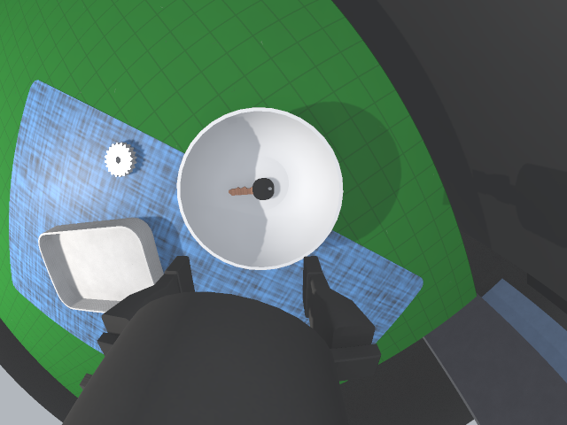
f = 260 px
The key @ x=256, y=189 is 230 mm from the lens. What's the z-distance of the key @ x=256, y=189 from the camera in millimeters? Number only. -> 230
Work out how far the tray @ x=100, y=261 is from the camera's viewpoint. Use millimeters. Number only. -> 250
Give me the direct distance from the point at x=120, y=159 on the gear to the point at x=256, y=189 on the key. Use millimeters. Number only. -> 138
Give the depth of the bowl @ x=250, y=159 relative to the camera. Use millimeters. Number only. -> 226
